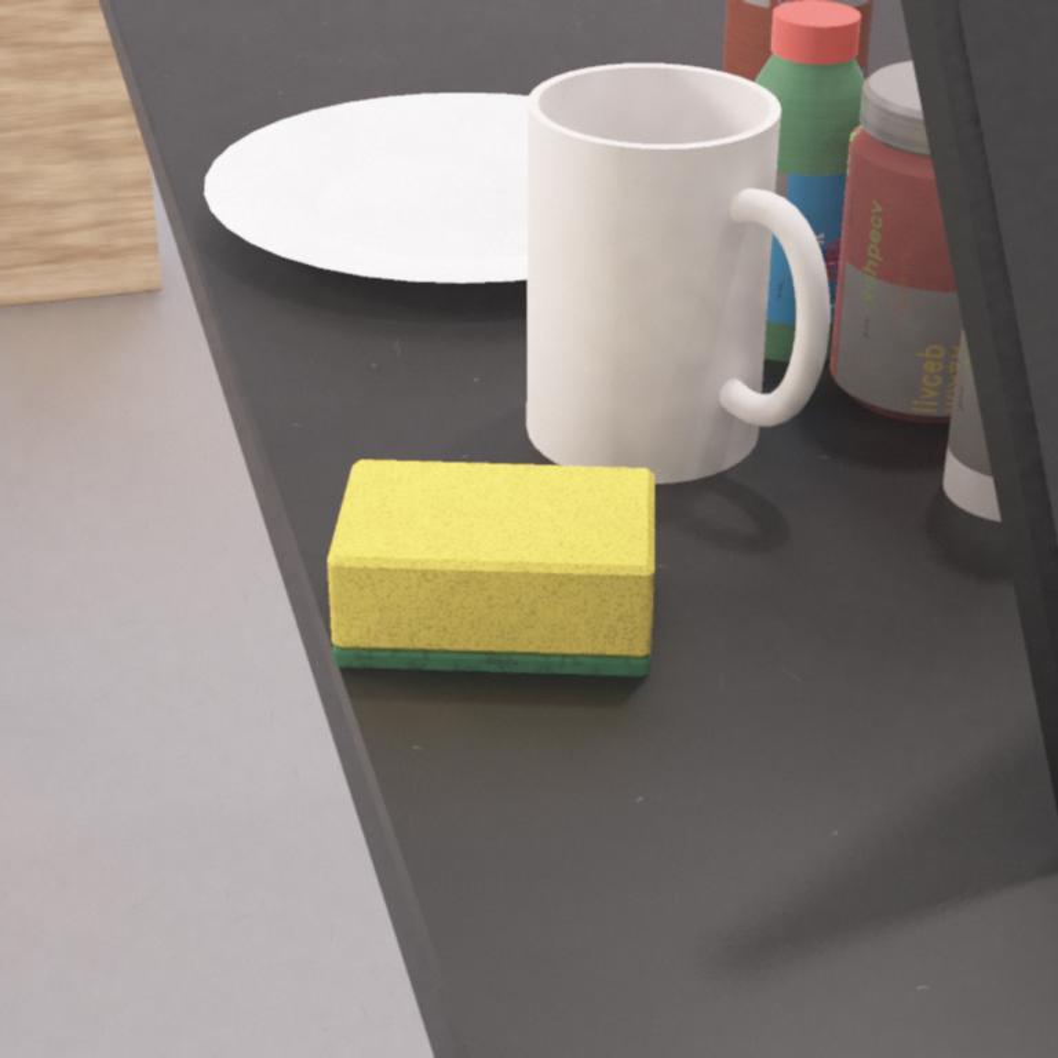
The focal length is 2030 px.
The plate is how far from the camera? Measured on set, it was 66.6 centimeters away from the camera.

66.6 centimeters

